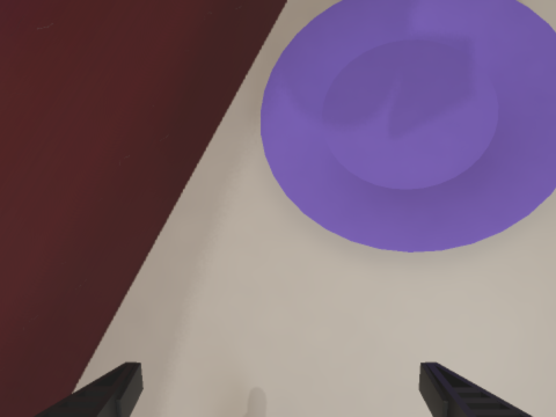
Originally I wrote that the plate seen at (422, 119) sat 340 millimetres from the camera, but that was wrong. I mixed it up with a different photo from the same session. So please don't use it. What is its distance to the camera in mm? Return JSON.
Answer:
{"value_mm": 277}
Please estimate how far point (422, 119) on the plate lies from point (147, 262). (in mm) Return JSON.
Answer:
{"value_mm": 215}
